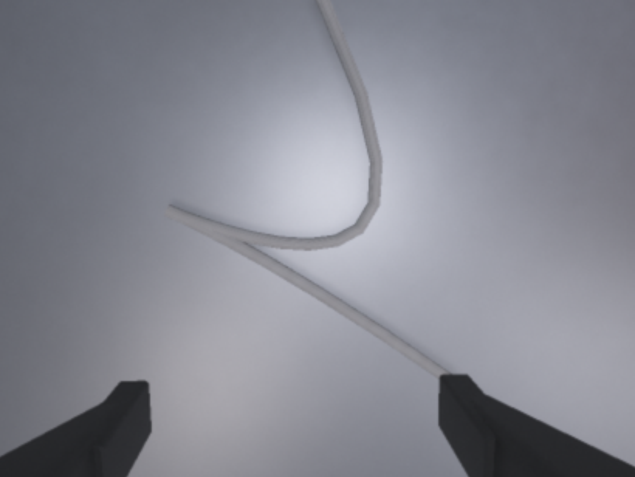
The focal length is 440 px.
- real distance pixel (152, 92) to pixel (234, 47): 4.6 cm
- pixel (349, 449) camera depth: 24.7 cm
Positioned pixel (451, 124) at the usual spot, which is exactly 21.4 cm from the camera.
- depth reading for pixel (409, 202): 21.9 cm
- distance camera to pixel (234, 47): 20.3 cm
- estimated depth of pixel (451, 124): 21.4 cm
